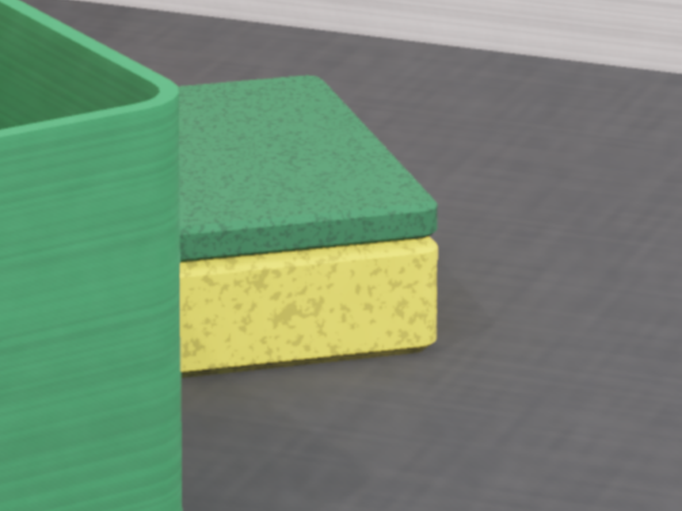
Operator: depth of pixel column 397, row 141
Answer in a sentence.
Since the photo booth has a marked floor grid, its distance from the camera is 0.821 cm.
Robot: Roughly 0.821 m. The 0.821 cm figure must have the wrong number or unit.
